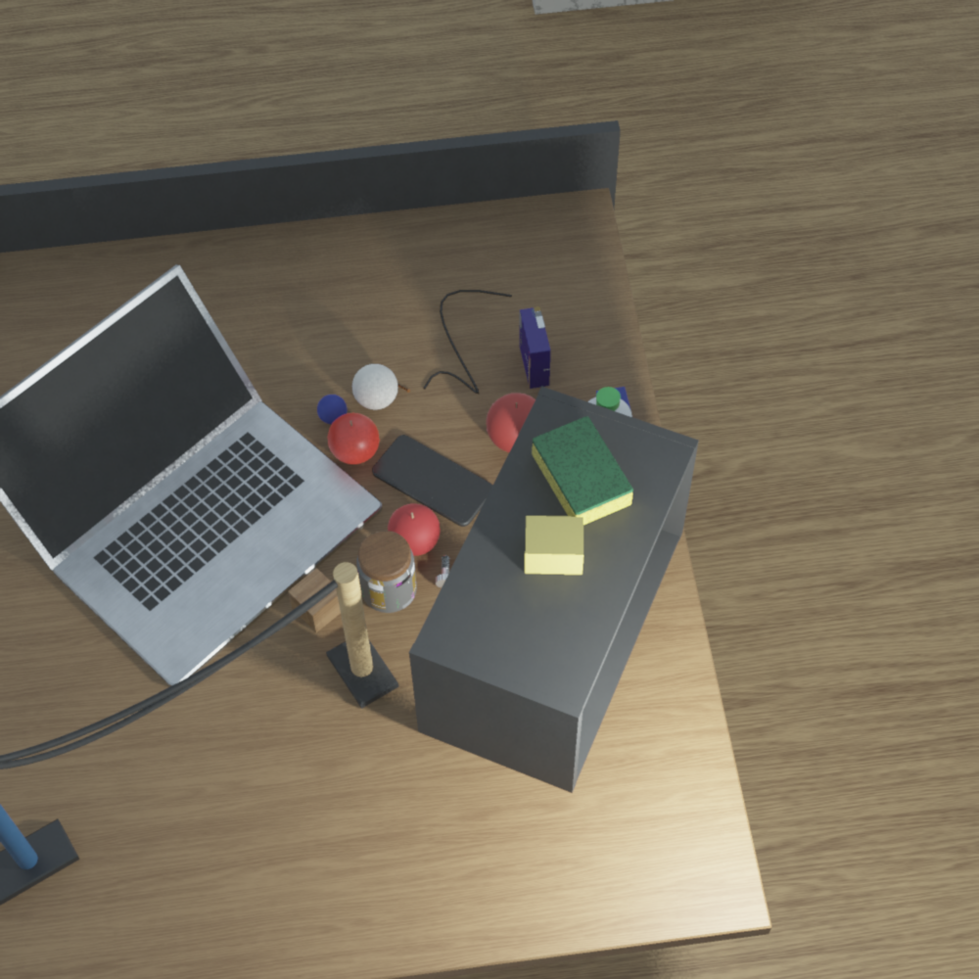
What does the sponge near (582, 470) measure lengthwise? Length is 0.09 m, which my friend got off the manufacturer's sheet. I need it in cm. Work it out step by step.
Actual span = 9.0 cm (as stated)
There's nothing to calculate: the length is 9.0 cm.
